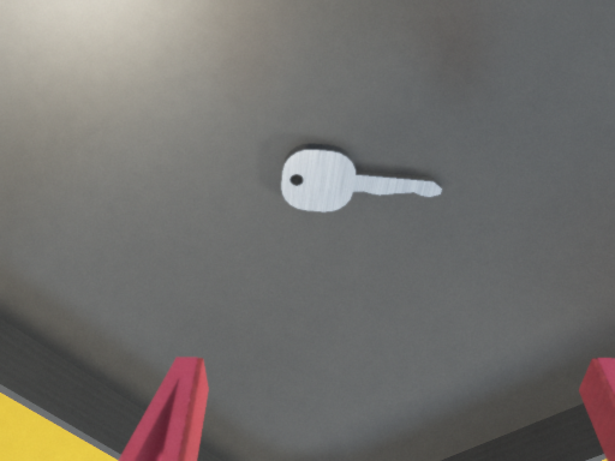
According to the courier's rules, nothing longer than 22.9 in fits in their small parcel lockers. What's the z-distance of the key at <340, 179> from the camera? about 6.9 in
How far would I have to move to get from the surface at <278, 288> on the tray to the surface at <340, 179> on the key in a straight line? about 2 in
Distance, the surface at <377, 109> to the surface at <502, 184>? about 1.8 in
